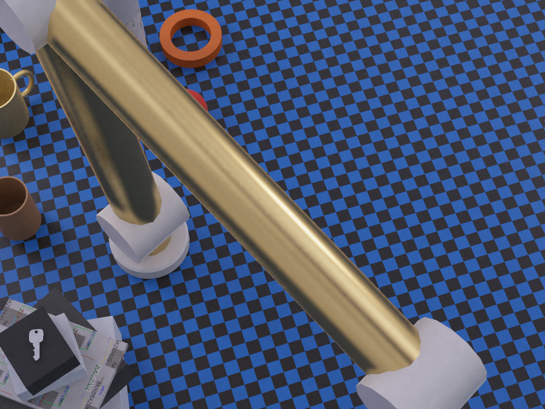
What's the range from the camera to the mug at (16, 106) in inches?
62 in
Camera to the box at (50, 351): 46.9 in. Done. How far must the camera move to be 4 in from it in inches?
42.9 in
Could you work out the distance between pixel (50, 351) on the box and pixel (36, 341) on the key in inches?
0.9 in
